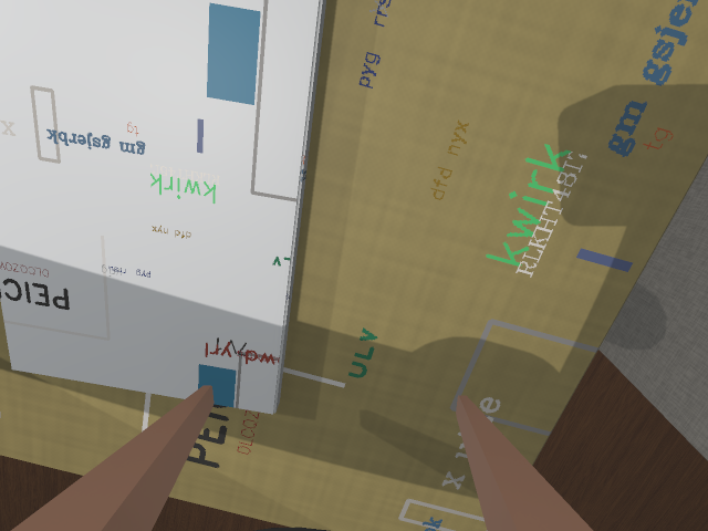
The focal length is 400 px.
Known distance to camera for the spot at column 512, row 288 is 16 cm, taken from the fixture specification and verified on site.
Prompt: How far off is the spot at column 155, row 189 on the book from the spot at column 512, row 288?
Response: I get 14.3 cm.

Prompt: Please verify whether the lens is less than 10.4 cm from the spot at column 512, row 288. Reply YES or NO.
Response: NO

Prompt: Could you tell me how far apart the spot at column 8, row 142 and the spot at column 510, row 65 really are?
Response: It comes to 17.9 cm.

